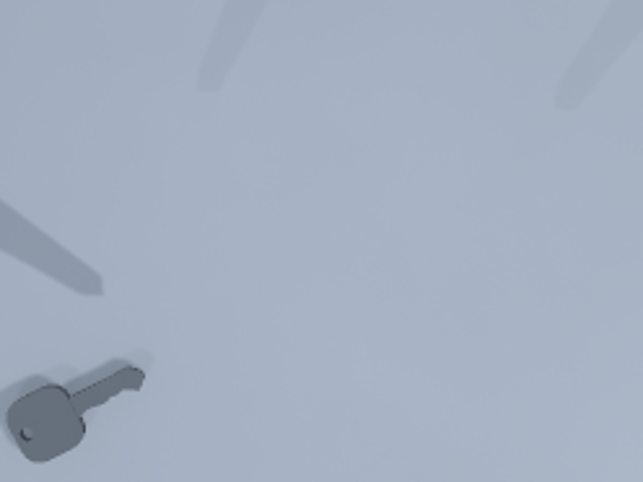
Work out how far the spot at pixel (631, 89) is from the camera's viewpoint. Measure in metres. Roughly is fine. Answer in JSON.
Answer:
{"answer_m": 0.21}
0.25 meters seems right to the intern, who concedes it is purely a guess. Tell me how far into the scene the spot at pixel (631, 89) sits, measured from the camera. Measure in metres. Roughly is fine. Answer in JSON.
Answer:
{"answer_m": 0.21}
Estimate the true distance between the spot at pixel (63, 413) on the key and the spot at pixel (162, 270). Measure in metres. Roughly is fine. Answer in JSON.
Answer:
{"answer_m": 0.05}
